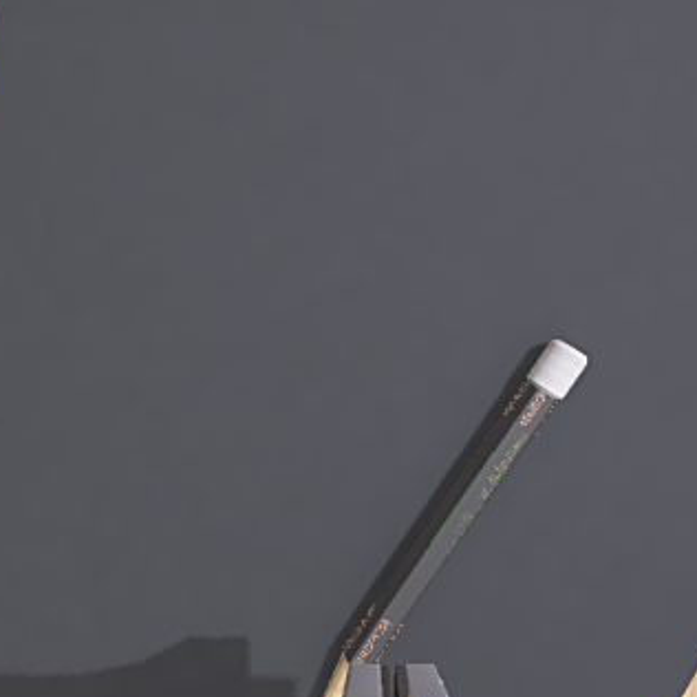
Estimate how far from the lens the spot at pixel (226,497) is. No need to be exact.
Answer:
19 centimetres
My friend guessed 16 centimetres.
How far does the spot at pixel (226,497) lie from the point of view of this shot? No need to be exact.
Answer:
19 centimetres
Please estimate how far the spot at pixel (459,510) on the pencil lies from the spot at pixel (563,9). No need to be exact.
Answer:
12 centimetres
